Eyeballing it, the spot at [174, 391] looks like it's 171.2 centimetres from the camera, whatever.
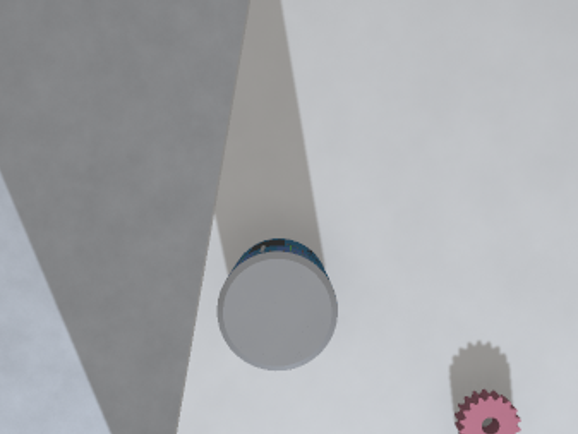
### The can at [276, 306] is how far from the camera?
40.5 centimetres

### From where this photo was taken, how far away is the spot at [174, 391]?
112.8 centimetres

